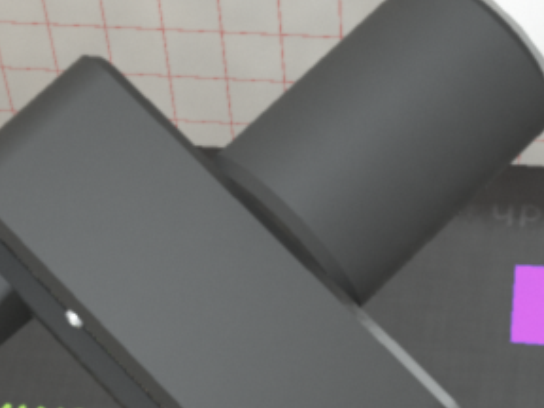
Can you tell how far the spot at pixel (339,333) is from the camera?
355mm
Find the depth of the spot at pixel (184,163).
366mm
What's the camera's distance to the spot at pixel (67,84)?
374mm
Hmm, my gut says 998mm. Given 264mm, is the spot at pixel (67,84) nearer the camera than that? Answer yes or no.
no
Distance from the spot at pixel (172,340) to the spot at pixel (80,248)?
31mm
